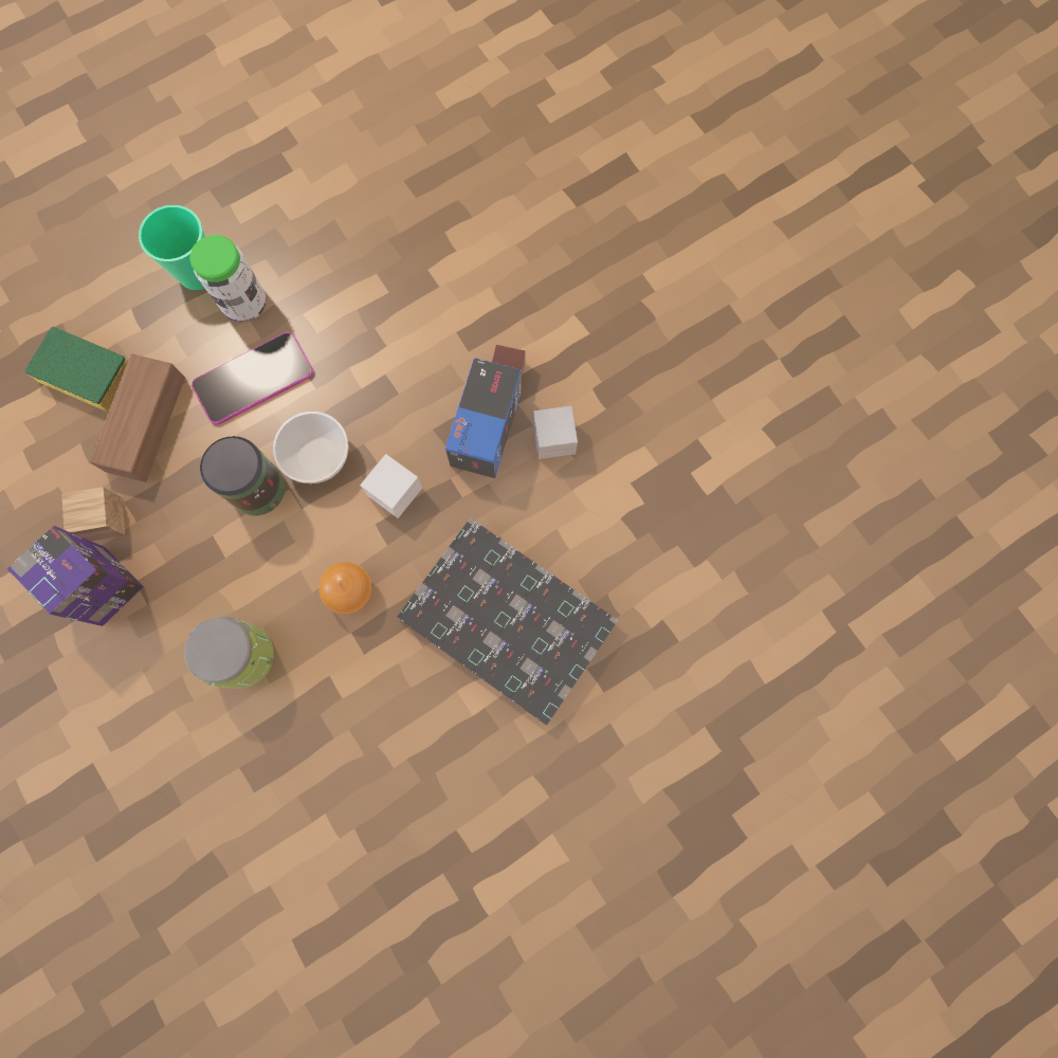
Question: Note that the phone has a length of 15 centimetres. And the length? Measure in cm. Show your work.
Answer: True size = 15.0 cm (as stated)
No estimate is needed, so the answer is 15.0 cm.
